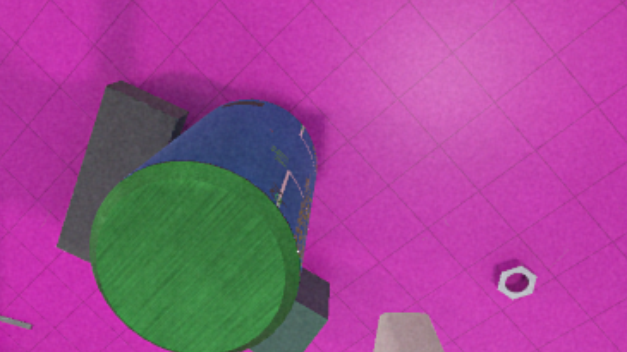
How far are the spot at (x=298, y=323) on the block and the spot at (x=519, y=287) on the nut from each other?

11.2 cm

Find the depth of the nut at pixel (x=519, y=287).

27.7 cm

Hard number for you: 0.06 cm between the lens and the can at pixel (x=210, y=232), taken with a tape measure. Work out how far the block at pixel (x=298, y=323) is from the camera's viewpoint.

25.3 cm

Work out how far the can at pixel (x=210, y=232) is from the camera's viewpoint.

About 14.9 cm, going by the photo. Is 0.06 cm a typo?

